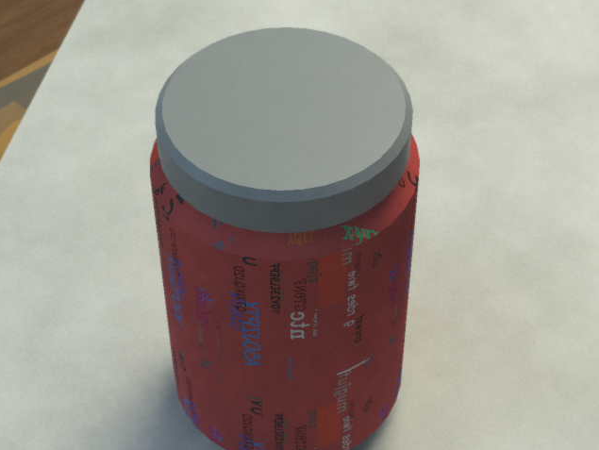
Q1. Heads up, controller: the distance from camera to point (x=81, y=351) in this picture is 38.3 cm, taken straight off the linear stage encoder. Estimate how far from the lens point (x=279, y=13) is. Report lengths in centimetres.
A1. About 49 cm.

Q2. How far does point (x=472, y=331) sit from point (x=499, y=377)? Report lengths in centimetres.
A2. About 1.8 cm.

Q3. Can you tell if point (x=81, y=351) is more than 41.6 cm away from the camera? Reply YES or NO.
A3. NO.

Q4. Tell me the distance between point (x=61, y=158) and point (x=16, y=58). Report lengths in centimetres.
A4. About 154.6 cm.

